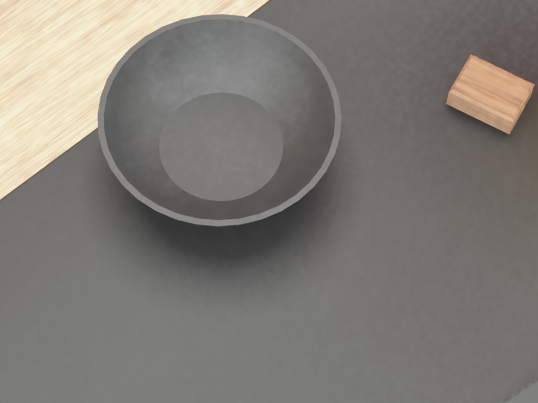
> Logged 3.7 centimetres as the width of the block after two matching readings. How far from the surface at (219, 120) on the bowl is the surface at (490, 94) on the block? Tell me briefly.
It comes to 13.9 centimetres.
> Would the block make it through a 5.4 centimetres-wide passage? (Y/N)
Y
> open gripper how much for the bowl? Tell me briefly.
11.7 centimetres wide.
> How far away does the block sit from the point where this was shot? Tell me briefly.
It's 73.2 centimetres away.
